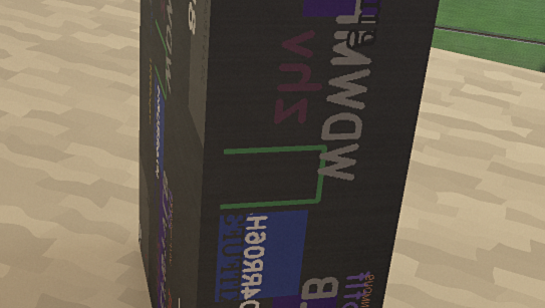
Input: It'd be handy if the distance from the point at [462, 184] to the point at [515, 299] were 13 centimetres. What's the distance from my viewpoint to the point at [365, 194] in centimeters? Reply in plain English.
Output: It's roughly 26 centimetres from the lens.
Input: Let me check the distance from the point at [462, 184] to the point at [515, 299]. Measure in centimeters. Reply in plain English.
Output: About 11 centimetres.
